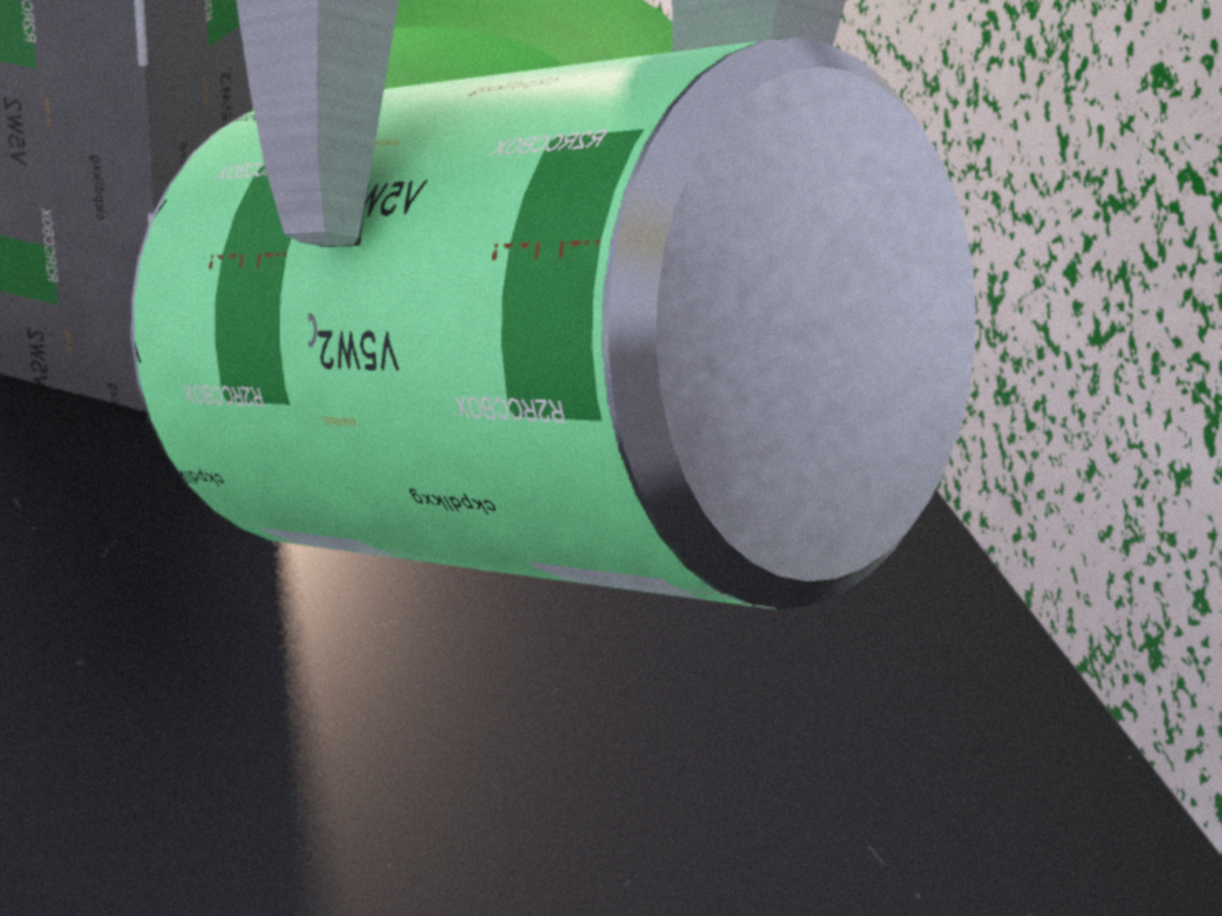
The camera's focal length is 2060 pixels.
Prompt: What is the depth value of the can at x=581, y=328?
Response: 24.8cm

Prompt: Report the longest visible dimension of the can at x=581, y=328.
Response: 12.5cm

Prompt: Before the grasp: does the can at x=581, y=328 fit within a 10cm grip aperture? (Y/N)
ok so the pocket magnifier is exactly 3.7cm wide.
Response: Y

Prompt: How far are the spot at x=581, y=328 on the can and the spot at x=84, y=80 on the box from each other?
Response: 48.4cm

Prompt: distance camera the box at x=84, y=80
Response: 70.1cm

